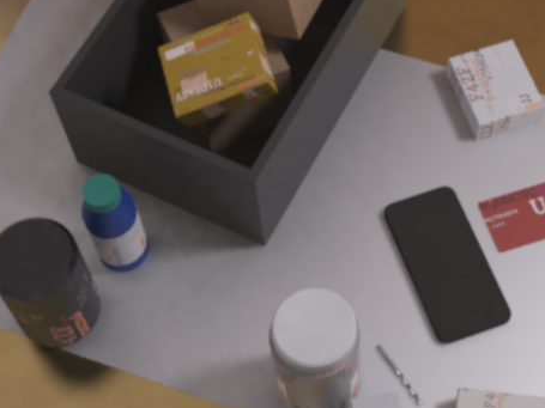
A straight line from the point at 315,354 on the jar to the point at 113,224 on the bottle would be 222 millimetres long.
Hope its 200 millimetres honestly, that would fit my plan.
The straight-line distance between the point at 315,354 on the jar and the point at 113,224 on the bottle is 222 millimetres.
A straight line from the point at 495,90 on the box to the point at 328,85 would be 165 millimetres long.
